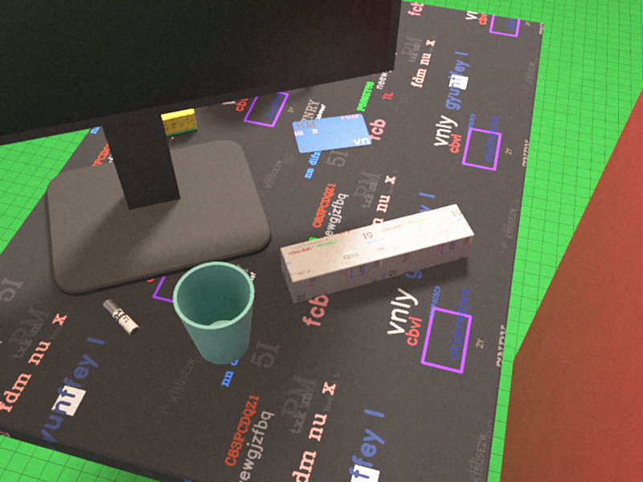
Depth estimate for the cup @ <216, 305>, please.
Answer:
about 627 mm
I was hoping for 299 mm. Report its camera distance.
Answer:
about 627 mm
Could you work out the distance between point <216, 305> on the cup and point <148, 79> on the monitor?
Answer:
about 210 mm
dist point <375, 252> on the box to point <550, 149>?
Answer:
about 1627 mm
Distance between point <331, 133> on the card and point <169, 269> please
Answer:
about 262 mm
